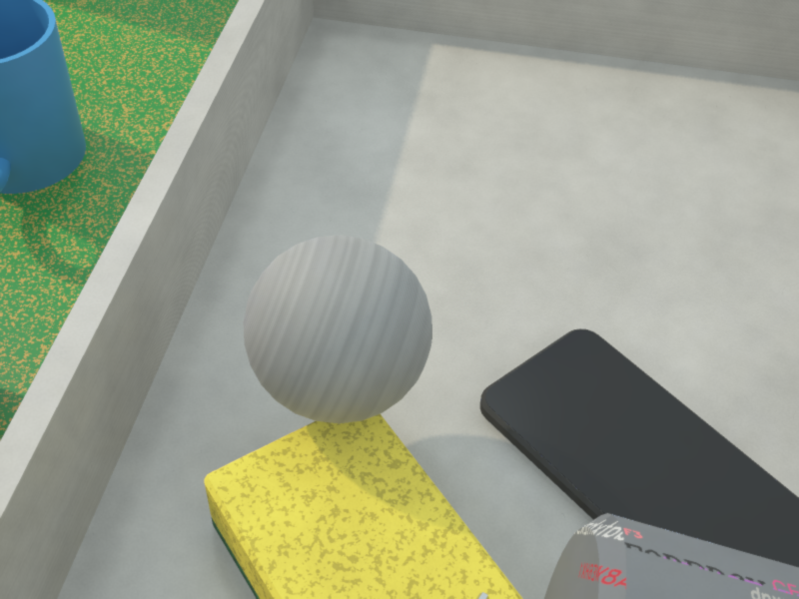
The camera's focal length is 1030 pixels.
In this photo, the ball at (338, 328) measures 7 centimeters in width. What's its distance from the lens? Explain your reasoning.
True size = 7.0 cm (your figure)
Edge pixels: (244, 328), (431, 328)
Size in pixels = 431 - 244 = 187 px
Distance = focal length × true size / size in pixels = 1030 × 7.0 / 187 = 38.6 cm
